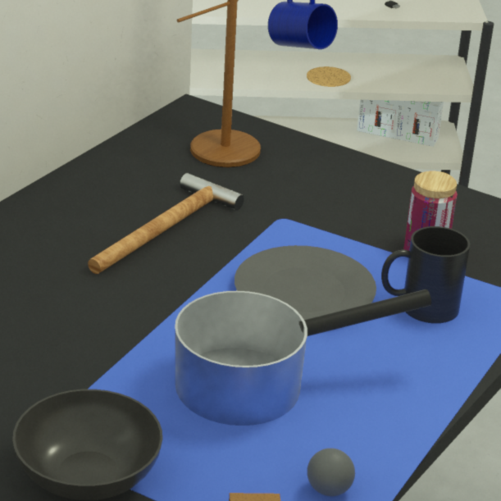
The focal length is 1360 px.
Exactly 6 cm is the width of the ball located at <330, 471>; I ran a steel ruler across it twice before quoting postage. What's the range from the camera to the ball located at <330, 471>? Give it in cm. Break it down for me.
True size ≈ 6.0 cm (your figure)
Opposite edges: (307, 471), (354, 471)
Apparent size = 354 − 307 = 47 px
Depth = focal length × true size / apparent size = 1360 × 6.0 / 47 = 173.6 cm
